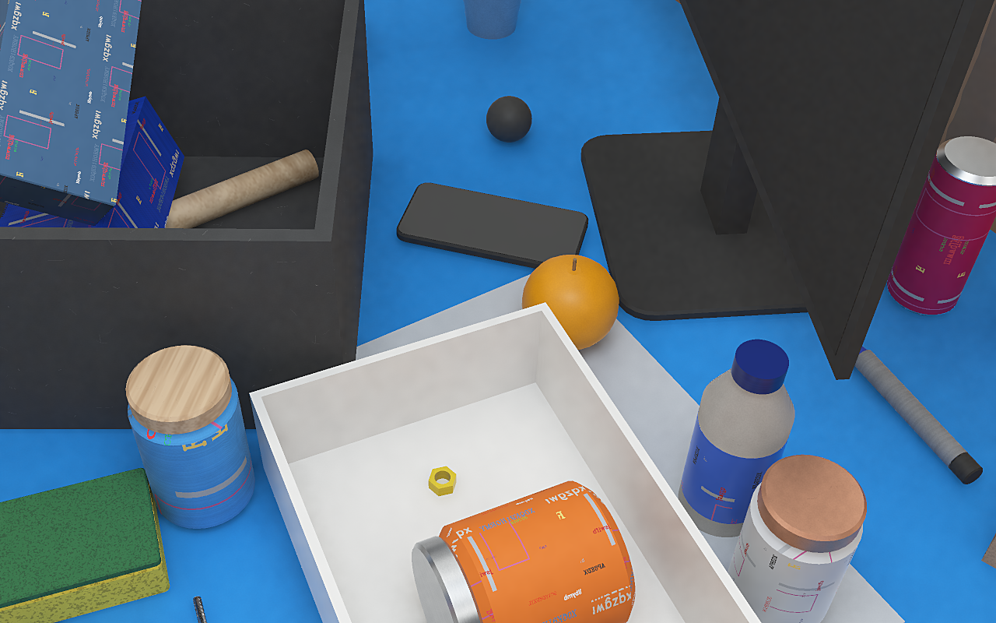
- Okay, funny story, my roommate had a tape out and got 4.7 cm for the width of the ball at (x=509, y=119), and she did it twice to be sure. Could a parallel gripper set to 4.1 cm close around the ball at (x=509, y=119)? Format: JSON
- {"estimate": false}
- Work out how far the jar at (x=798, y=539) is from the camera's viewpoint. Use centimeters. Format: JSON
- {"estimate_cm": 73}
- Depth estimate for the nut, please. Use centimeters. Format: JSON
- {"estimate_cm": 89.4}
